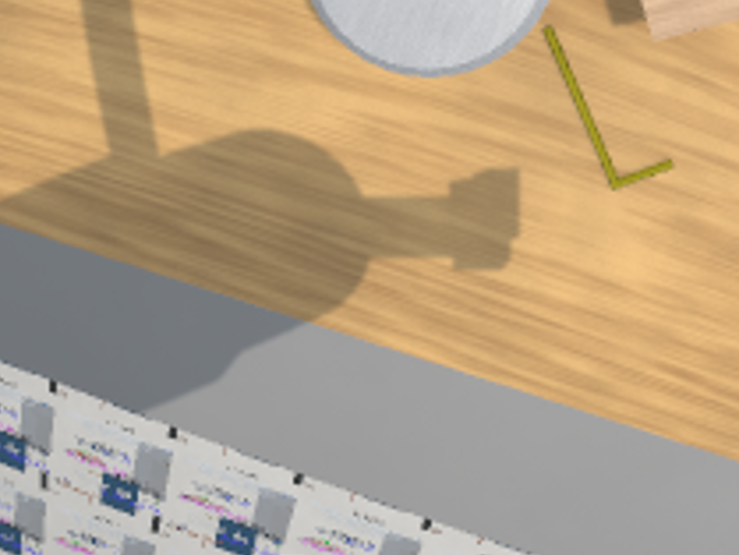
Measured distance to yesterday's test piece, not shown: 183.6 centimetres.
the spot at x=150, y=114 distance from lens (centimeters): 40.3
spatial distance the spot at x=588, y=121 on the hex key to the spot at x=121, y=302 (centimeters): 21.6
